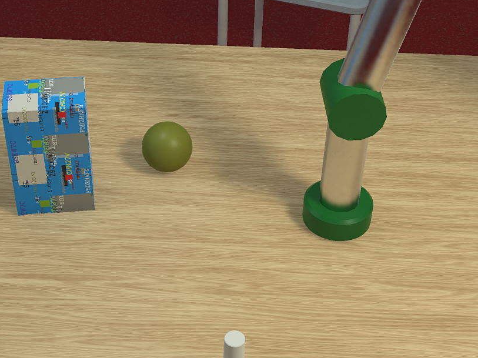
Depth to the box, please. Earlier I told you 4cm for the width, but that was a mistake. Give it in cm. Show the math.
Actual size ≈ 9.6 cm
Edges: (7, 149), (89, 142)
Size in pixels = √((89 − 7)² + (149 − 142)²) = 82 px
Focal length ≈ 930 px
Distance = focal length × actual size / size in pixels = 930 × 9.6 / 82 = 108.9 cm
